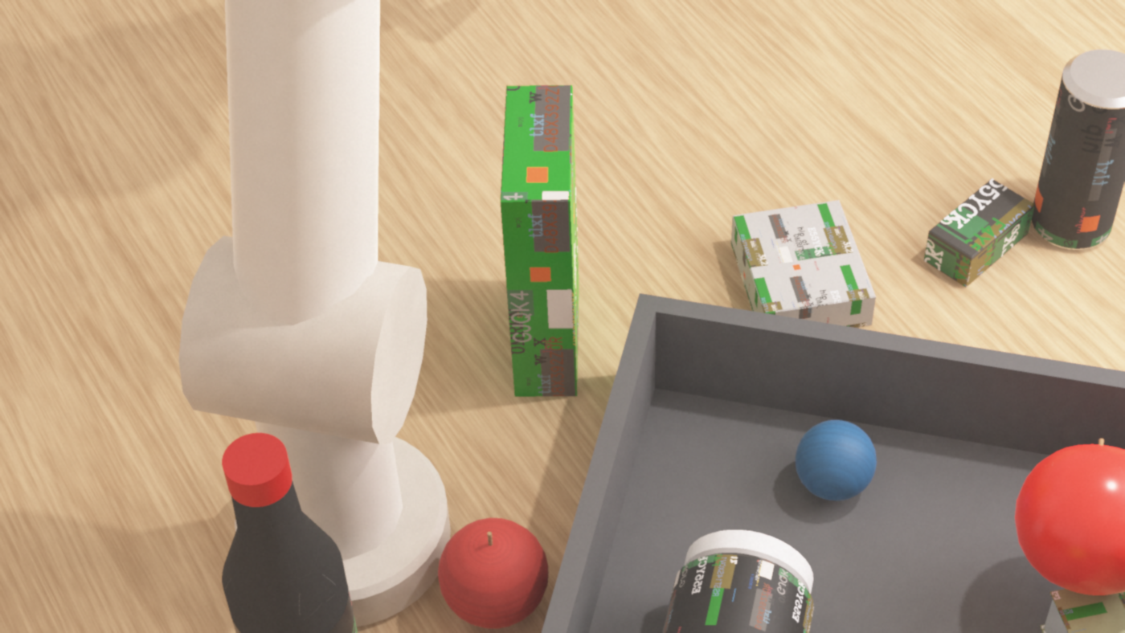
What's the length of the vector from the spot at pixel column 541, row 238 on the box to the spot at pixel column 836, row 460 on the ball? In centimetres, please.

21.1 cm.

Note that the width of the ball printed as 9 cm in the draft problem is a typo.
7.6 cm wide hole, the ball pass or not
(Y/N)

Y.

